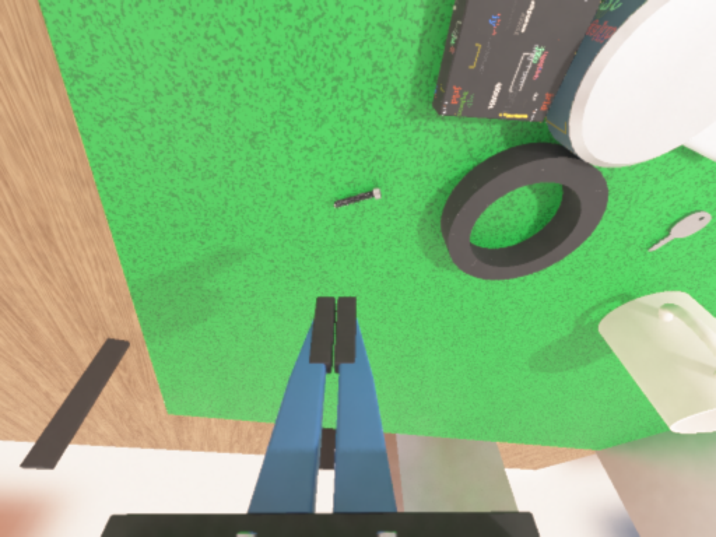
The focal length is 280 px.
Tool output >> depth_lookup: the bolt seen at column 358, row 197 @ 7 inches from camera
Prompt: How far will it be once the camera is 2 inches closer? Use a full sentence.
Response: It works out to 5 inches.

